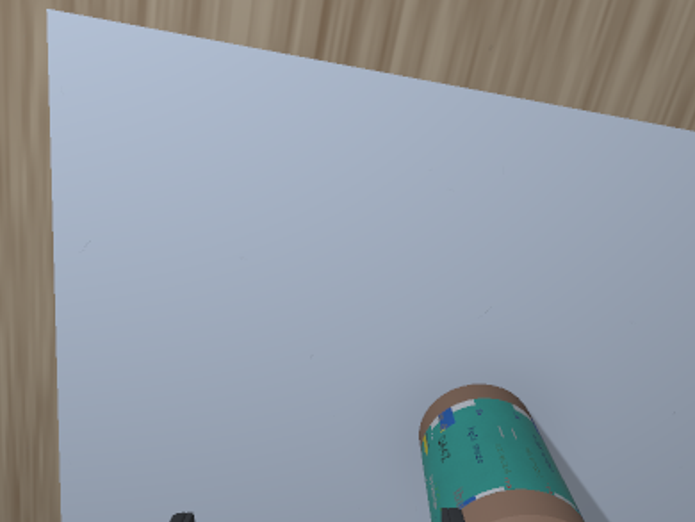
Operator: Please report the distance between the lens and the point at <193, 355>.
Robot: 29.1 centimeters
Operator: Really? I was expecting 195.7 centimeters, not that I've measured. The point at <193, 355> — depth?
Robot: 29.1 centimeters
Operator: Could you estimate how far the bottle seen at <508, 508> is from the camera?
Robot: 20.1 centimeters
